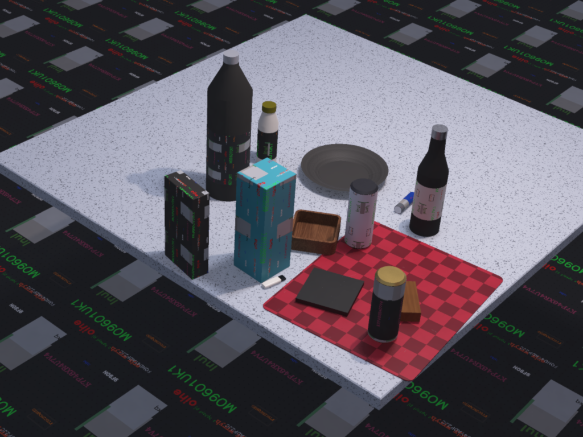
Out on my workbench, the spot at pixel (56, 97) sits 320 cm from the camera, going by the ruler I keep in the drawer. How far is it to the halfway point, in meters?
1.6 m

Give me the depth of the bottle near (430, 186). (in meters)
1.66 m

